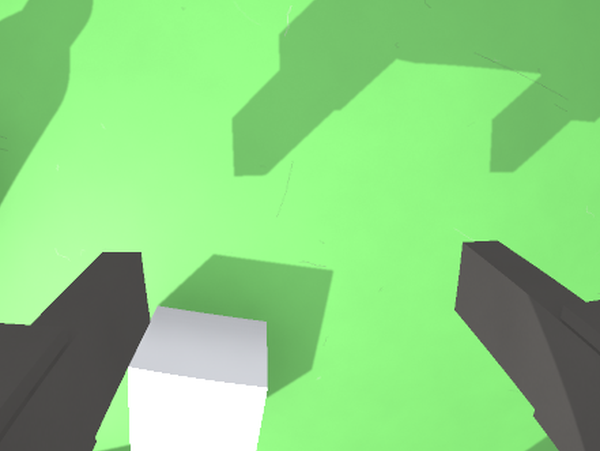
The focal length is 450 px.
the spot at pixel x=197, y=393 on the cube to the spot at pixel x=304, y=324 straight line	6.9 cm
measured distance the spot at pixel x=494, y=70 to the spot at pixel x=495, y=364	15.8 cm
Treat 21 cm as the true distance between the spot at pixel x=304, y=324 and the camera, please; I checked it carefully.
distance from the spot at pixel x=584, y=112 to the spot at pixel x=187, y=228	20.4 cm
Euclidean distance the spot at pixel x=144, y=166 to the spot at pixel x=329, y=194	8.1 cm
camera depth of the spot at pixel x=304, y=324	21 cm
